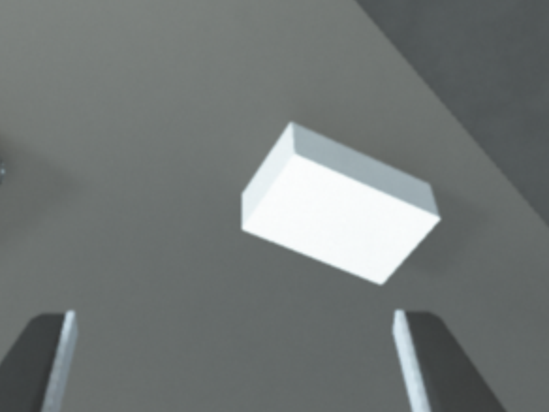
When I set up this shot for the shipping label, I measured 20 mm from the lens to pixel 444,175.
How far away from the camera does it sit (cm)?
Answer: It looks closer to 20.3 cm, so I'd double-check that 20 mm.
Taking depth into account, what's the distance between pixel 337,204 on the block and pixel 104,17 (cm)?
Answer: around 6.9 cm
